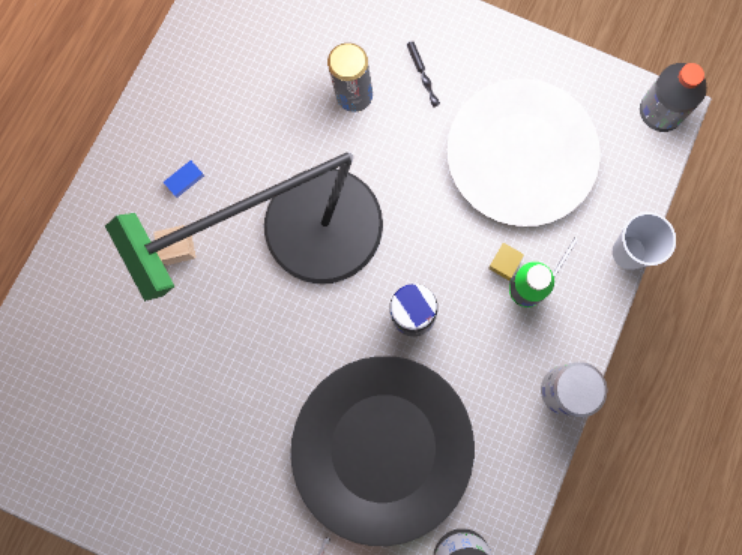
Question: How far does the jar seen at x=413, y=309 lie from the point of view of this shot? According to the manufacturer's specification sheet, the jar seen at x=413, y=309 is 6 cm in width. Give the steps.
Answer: Real span ≈ 6.0 cm (your figure)
Edges: (389, 309), (437, 309)
Span in the image = 437 − 389 = 48 px
Focal length ≈ 870 px
Depth = focal length × real span / span in the image = 870 × 6.0 / 48 = 108.8 cm
